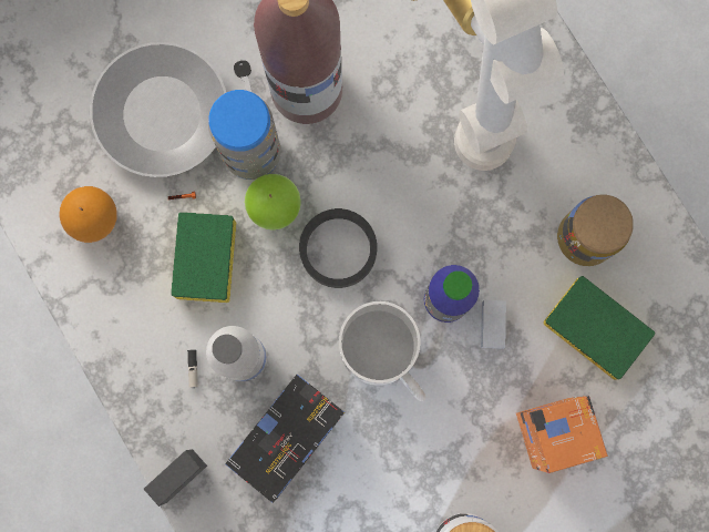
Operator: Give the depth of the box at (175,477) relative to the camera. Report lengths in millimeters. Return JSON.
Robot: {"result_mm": 1275}
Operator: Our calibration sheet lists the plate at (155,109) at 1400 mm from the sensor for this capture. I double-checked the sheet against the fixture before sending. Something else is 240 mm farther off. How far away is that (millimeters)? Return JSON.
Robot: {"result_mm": 1640}
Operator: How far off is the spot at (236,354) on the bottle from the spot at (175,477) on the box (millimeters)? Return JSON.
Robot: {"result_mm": 194}
